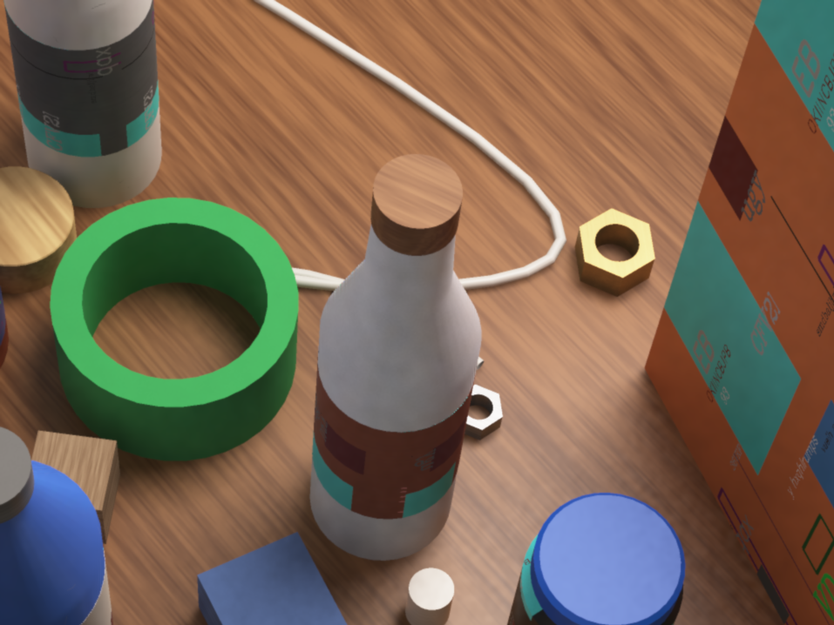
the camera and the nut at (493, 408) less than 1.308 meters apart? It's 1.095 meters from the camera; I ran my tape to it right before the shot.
Yes.
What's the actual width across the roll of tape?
~0.113 meters.
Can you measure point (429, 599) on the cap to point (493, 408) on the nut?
~0.116 meters.
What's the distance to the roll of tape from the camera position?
~1.1 meters.
